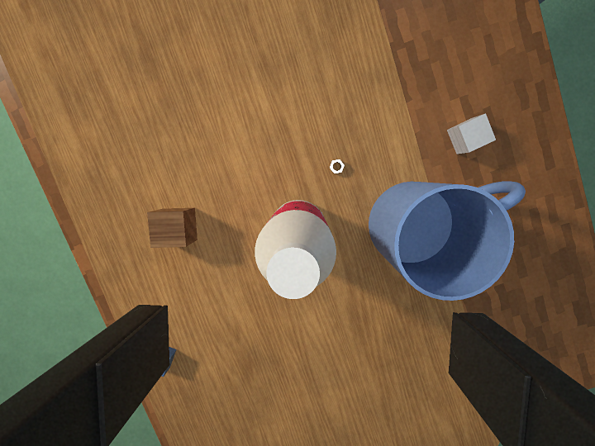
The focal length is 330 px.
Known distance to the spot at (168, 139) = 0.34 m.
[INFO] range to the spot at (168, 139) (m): 0.34
